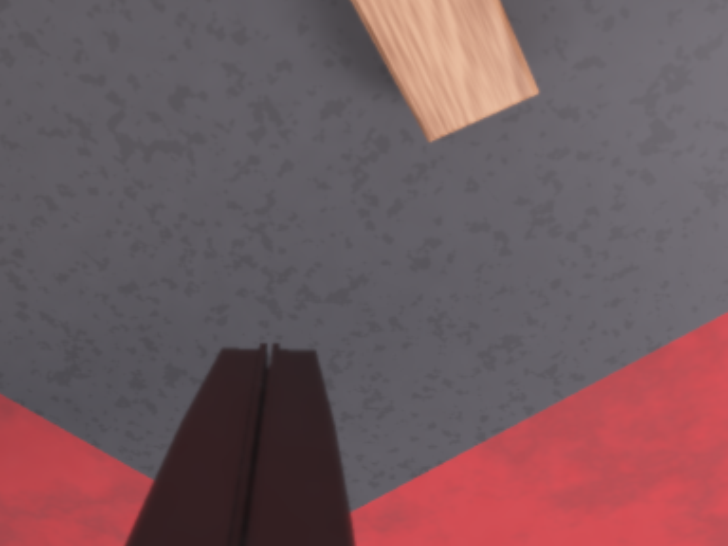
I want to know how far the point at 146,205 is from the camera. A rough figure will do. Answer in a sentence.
The distance between the lens and the point at 146,205 is 22 centimeters.
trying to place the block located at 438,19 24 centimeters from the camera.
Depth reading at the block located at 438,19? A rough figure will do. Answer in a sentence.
The depth of the block located at 438,19 is 16 centimeters.
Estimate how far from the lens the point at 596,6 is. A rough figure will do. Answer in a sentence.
The point at 596,6 sits 18 centimeters from the camera.
